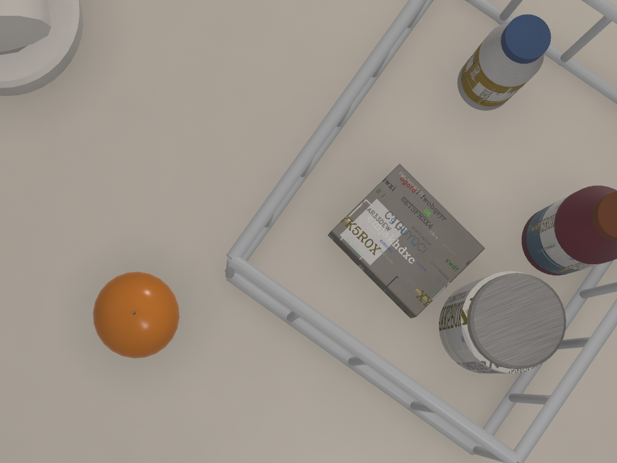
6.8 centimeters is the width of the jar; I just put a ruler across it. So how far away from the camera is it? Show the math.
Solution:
Real span: about 6.8 cm (given)
Edge pixels: (502, 272), (502, 373)
Span in pixels = 373 - 272 = 101 px
Focal length: about 1290 px
Depth = focal length * real span / span in pixels = 1290 * 6.8 / 101 = 86.9 cm
